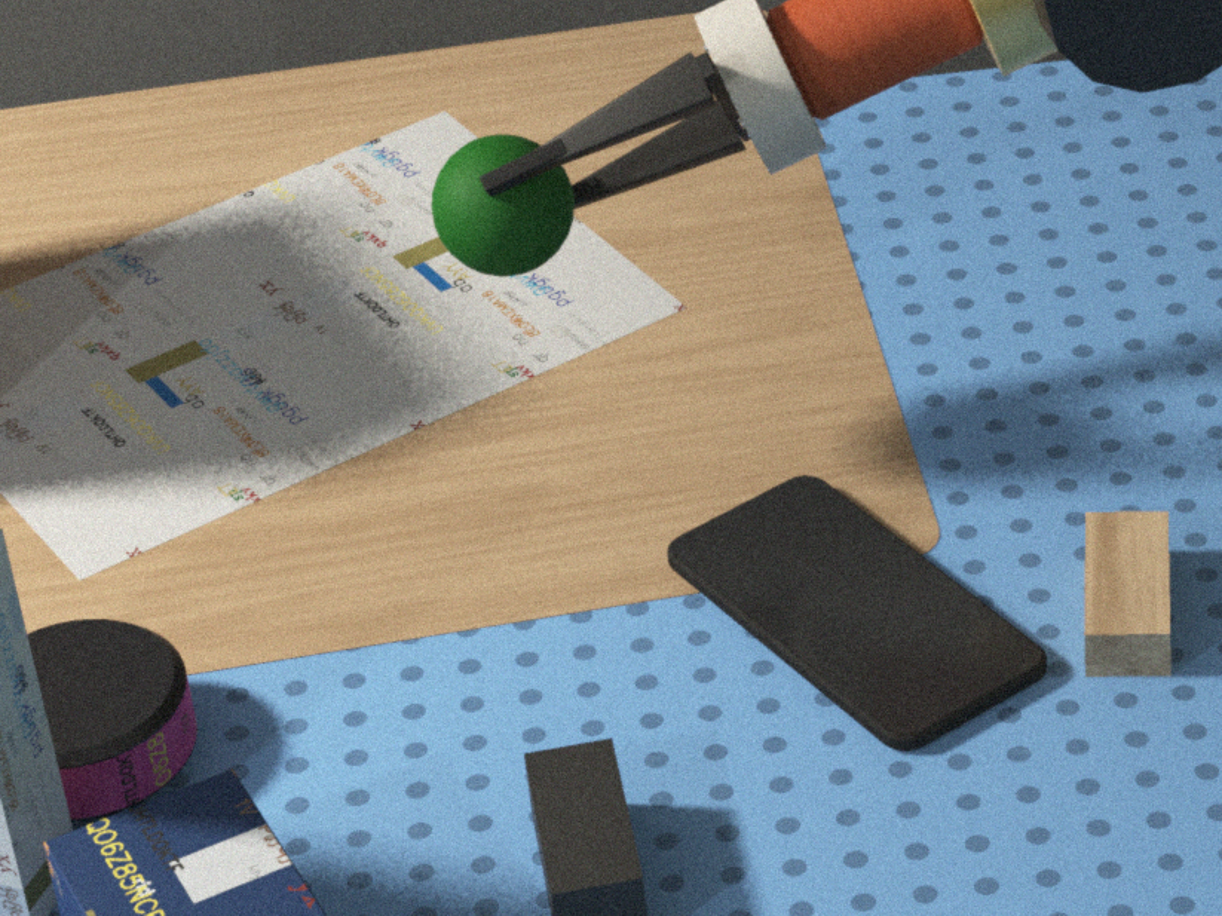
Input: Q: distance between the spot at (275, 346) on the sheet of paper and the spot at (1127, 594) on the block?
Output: About 0.42 m
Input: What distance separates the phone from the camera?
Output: About 1.53 m
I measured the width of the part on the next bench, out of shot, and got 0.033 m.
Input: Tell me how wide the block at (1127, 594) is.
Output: About 0.03 m
